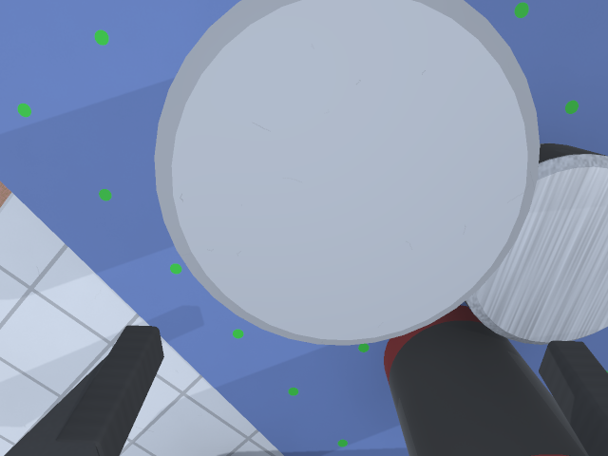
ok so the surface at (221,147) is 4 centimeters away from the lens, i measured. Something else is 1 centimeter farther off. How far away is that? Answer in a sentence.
That comes to 5 centimeters.
